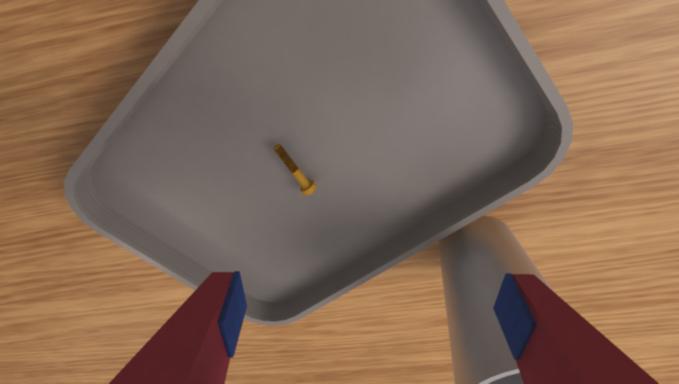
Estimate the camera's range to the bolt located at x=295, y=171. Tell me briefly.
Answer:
Maybe 20.5 centimeters.
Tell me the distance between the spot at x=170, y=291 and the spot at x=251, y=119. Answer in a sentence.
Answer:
It's about 17 centimeters.
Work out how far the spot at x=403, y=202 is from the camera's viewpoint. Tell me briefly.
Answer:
Roughly 22.3 centimeters from the viewpoint.
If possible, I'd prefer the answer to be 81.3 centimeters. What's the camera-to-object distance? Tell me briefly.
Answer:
Somewhere near 22.3 centimeters.
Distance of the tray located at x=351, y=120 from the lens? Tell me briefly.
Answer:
19.3 centimeters.
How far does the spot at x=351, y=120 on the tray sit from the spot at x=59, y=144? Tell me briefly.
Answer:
Straight line: 16.9 centimeters.
